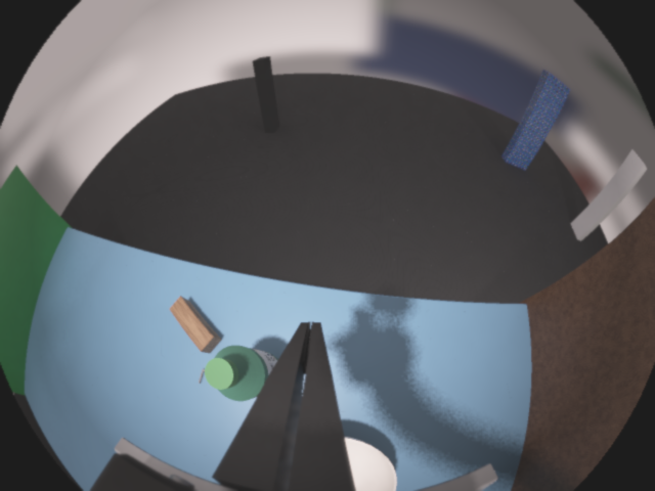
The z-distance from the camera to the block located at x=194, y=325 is 0.277 m.
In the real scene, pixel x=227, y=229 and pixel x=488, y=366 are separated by 1.433 m, point to point.
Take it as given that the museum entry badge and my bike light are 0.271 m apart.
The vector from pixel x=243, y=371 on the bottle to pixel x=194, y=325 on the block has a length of 0.163 m.
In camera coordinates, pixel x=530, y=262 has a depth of 1.165 m.
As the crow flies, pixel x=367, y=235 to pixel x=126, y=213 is 2.197 m.
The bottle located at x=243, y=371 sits 0.172 m from the camera.
